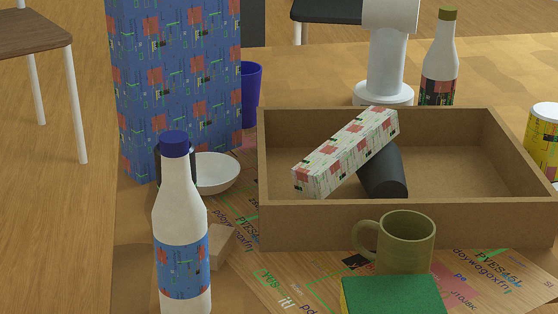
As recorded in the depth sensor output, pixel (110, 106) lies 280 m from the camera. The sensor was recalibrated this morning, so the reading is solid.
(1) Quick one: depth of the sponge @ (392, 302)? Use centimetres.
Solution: ~75.3 cm
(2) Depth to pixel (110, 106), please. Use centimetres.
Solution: About 275.7 cm, going by the photo. Is 280 m a typo?
